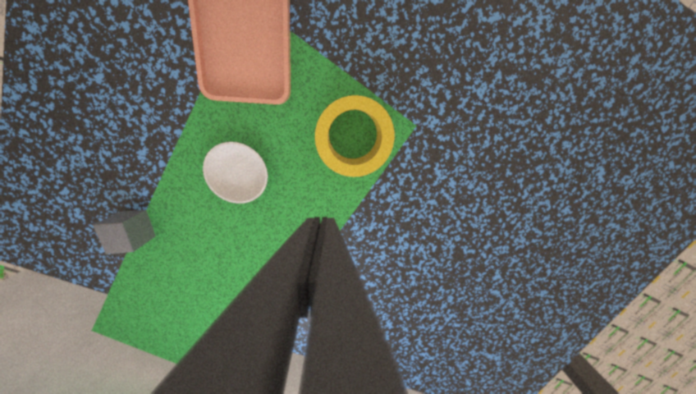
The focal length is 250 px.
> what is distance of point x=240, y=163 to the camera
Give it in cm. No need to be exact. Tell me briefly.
The camera is separated from point x=240, y=163 by 40 cm.
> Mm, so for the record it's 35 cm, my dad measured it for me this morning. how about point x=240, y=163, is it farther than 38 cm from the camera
No.
